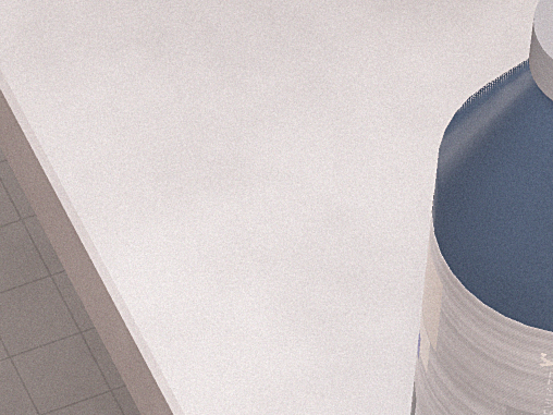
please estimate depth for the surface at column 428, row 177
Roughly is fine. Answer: 1.18m
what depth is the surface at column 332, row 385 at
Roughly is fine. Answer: 1.14m
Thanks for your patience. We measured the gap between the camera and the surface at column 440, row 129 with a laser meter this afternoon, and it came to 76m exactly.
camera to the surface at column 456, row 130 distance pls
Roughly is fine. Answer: 1.03m
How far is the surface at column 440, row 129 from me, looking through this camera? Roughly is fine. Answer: I think there's been a mix-up: it looks like 1.19m, not 76m.
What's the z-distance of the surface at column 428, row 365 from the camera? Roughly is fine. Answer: 1.07m
